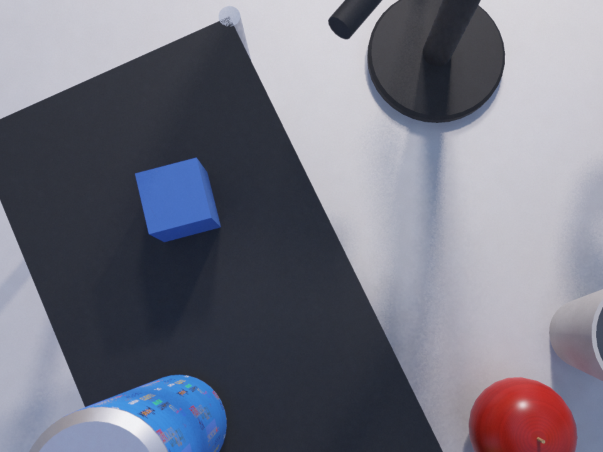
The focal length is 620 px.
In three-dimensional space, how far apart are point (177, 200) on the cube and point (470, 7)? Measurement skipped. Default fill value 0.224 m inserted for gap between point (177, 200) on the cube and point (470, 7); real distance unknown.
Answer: about 0.27 m
